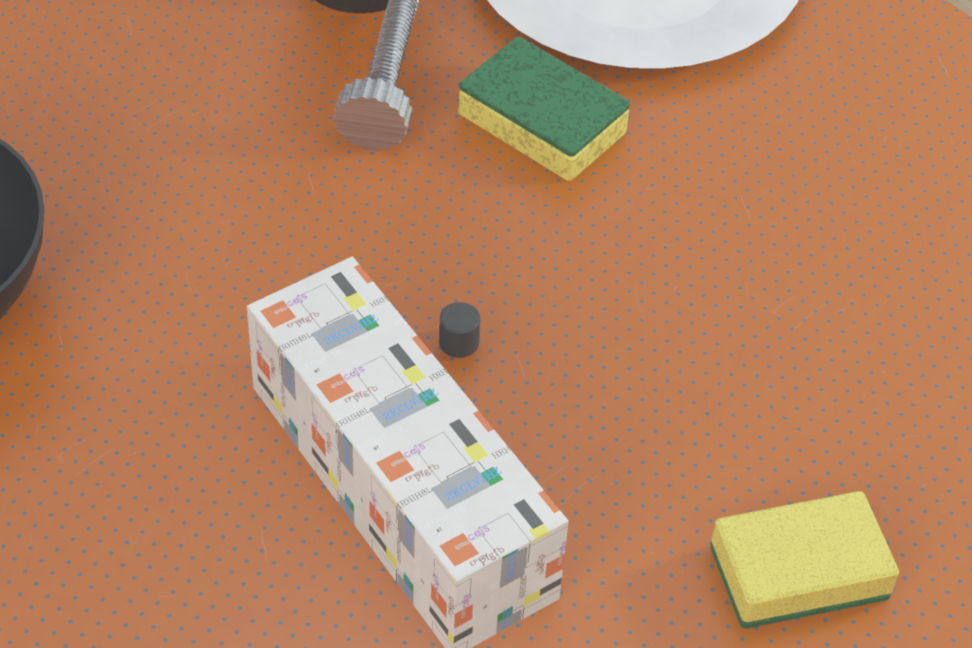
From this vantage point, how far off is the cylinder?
1.21 m
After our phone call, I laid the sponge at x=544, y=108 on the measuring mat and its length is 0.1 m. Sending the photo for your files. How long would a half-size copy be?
0.05 m
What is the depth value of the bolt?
1.31 m
